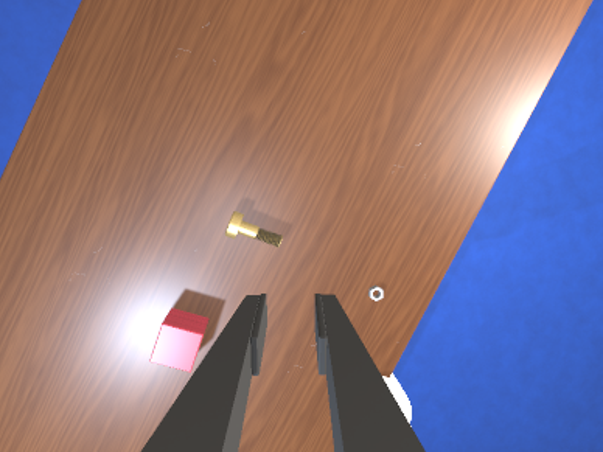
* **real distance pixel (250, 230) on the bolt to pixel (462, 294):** 123.7cm.
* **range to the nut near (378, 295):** 47.8cm.
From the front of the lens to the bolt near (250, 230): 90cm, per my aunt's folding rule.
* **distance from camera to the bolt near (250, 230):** 90cm.
